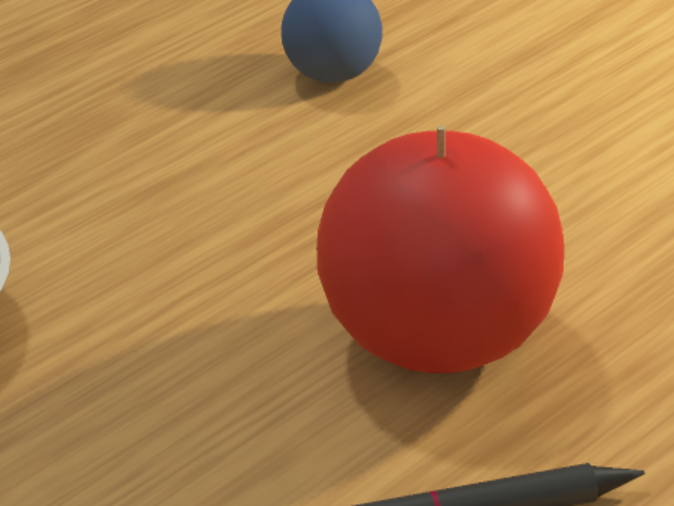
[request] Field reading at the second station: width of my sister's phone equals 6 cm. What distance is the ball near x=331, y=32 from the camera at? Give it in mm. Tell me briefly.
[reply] The ball near x=331, y=32 sits 740 mm from the camera.
